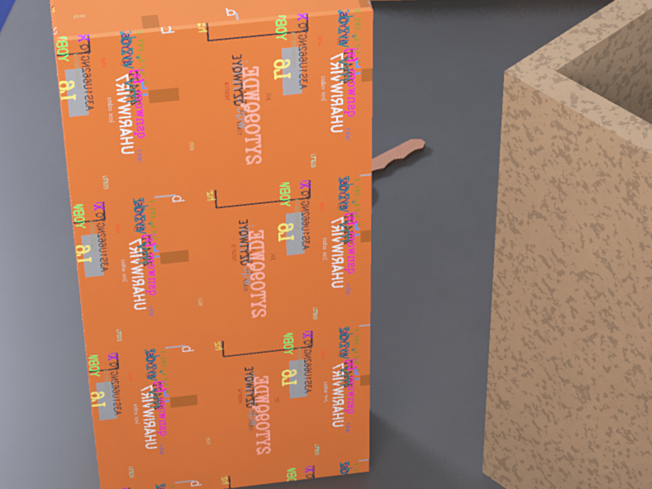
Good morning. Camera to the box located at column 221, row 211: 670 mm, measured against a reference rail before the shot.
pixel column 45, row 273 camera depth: 826 mm
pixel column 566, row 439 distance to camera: 709 mm
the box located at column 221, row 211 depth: 670 mm
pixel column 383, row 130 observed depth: 887 mm
